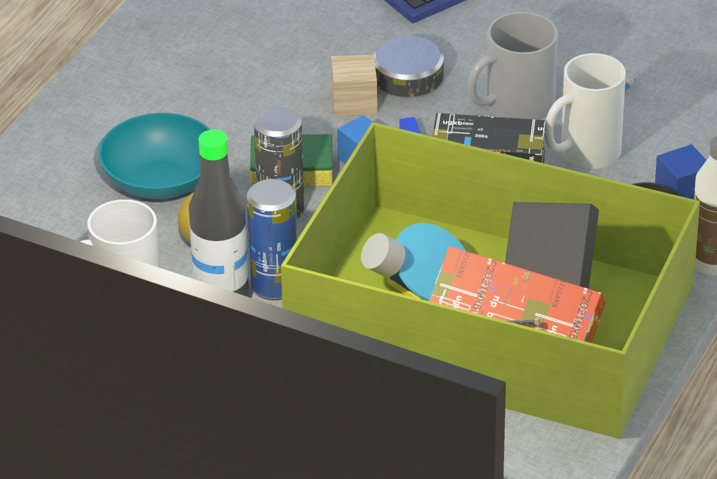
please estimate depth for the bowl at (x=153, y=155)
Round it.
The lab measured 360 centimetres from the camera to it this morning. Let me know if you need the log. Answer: 360 centimetres.
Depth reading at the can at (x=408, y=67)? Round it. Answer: 367 centimetres.
